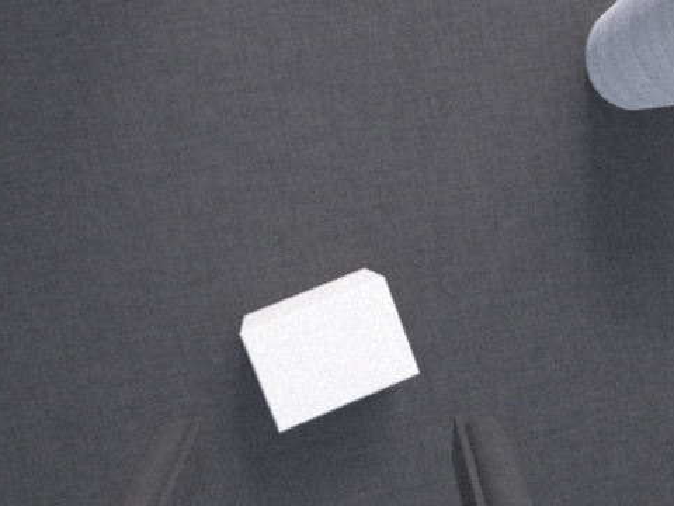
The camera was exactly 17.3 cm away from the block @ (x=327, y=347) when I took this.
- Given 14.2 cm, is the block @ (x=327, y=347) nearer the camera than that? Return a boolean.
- false
